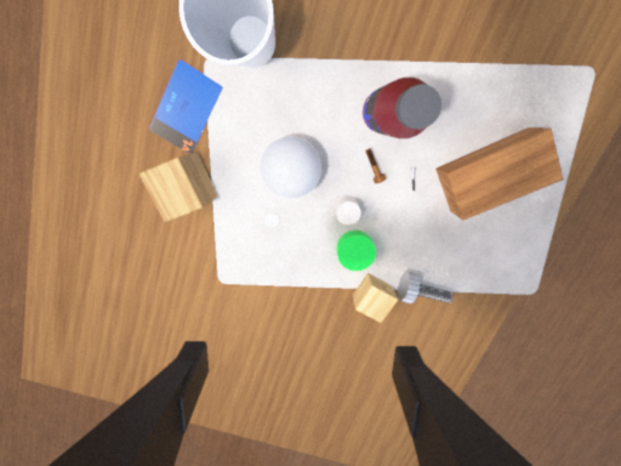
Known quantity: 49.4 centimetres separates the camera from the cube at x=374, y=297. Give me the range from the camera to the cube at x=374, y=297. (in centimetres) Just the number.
49.4

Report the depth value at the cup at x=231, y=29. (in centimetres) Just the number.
42.4

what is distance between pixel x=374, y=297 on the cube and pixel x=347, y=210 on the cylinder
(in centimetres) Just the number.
13.6

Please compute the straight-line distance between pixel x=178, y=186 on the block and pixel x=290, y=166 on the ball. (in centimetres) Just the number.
14.3

